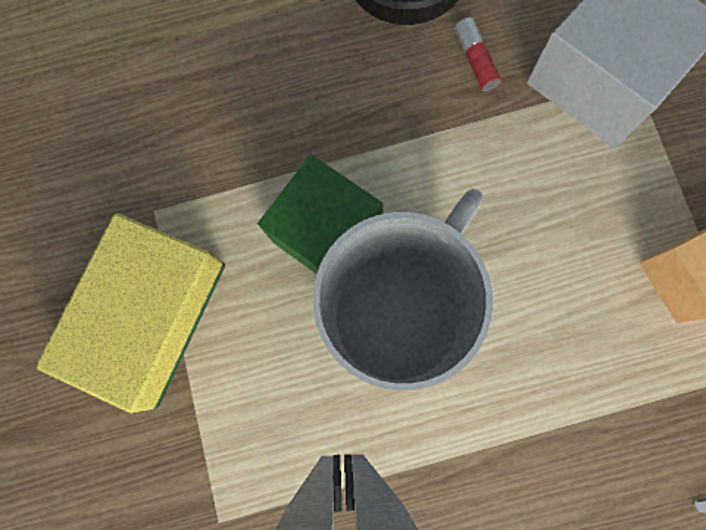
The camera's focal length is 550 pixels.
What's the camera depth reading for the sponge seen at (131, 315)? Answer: Roughly 327 mm.
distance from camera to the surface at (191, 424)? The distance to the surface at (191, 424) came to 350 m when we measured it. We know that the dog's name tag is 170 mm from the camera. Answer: About 351 mm, going by the photo. Is 350 m a typo?
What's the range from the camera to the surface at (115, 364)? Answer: 322 mm from the camera.
